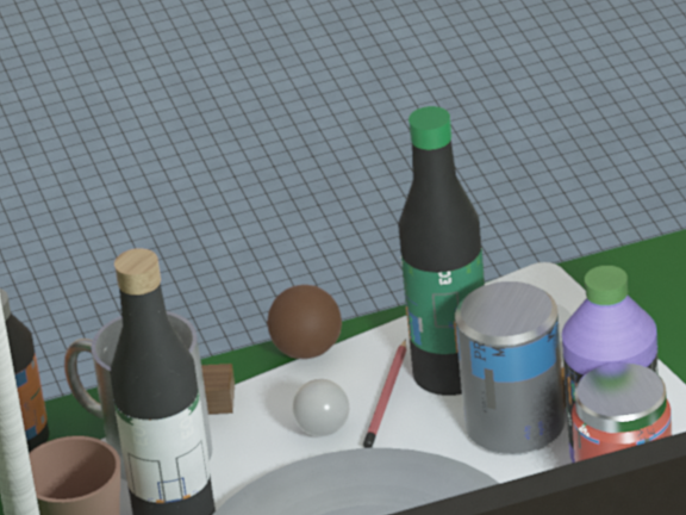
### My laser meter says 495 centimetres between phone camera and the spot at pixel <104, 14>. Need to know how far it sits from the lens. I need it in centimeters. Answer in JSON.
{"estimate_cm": 495}

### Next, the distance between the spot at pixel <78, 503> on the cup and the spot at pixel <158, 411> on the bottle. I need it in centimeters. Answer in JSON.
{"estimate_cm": 9}

